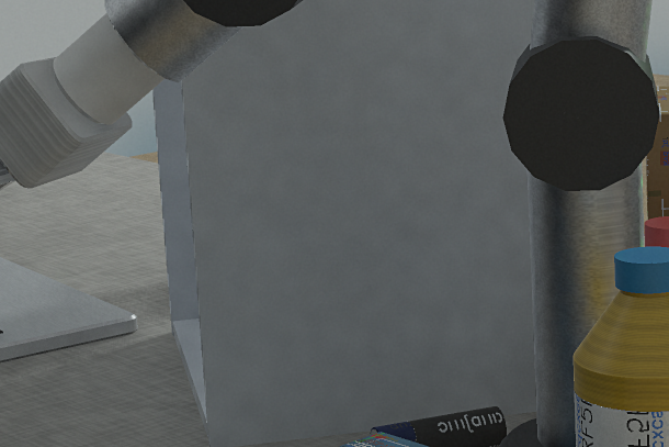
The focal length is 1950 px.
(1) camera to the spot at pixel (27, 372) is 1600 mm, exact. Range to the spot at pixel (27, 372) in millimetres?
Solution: 1600 mm
